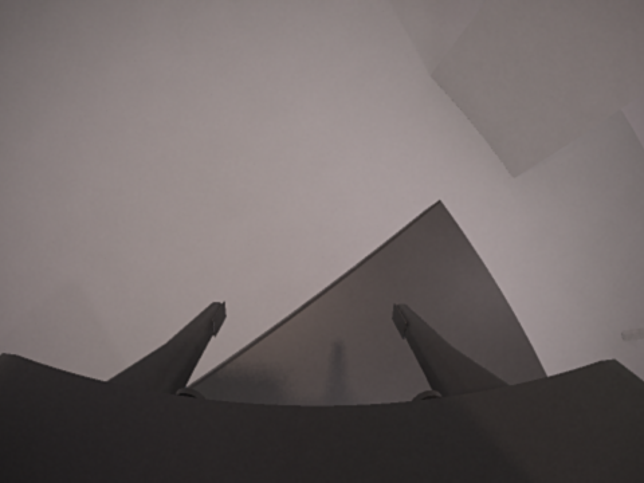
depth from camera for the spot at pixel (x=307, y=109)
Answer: Roughly 112.5 cm.
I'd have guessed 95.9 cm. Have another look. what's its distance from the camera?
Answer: 112.5 cm.
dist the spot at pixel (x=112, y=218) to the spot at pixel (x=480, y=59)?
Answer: Straight line: 156 cm.
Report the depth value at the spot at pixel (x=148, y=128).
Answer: Depth: 95.8 cm.
